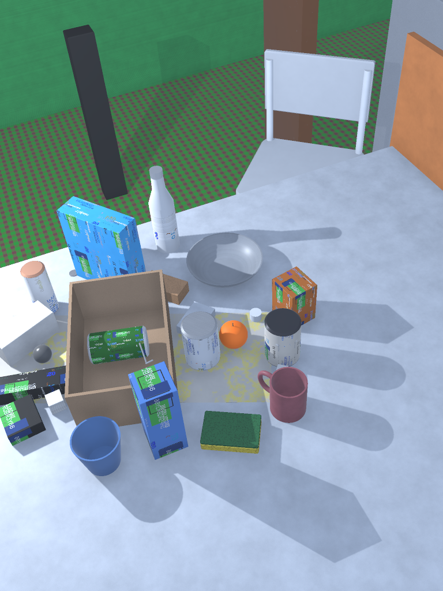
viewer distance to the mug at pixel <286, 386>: 49.4 inches.
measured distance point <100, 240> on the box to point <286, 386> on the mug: 20.1 inches.
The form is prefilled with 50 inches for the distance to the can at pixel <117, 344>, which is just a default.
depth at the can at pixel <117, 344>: 51.3 inches.
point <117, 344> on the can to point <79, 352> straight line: 3.5 inches.
